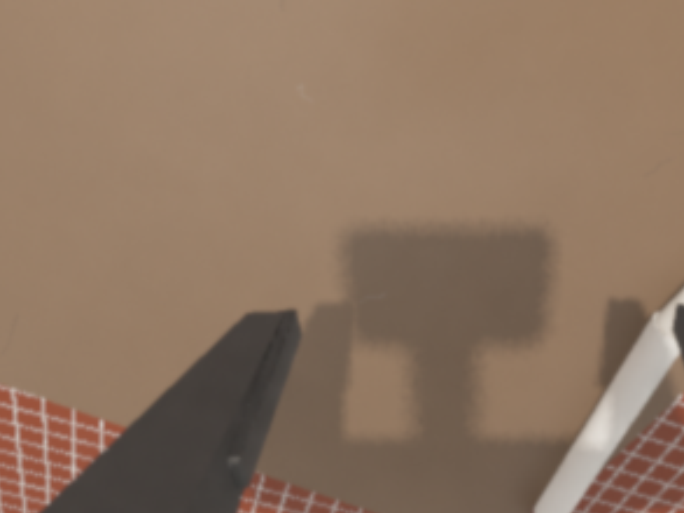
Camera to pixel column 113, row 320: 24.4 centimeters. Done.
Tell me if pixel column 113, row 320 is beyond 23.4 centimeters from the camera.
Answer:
yes
